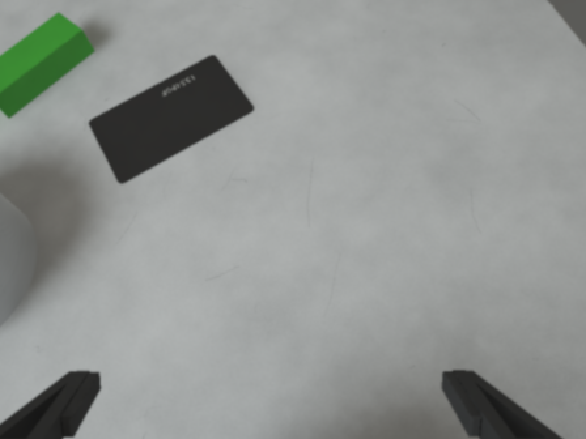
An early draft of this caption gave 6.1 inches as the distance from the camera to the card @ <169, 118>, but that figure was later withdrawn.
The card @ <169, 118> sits 12.5 inches from the camera.
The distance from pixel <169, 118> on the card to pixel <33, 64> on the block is 3.6 inches.
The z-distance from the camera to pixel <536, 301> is 9.6 inches.
